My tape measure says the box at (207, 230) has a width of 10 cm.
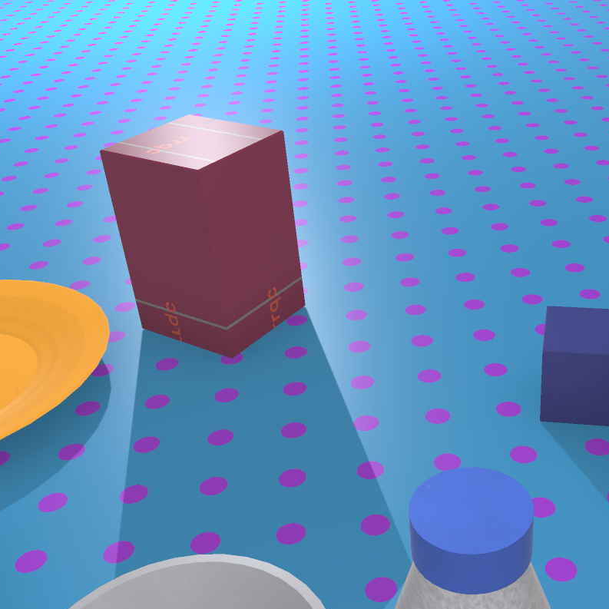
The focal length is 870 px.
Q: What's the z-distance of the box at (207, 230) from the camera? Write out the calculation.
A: True size = 10.0 cm, as given
Endpoints: (125, 257), (293, 216)
Size in the image = √((293 − 125)² + (257 − 216)²) = 173 px
Distance from the camera = focal length × true size ÷ size in the image = 870 × 10.0 ÷ 173 = 50.3 cm
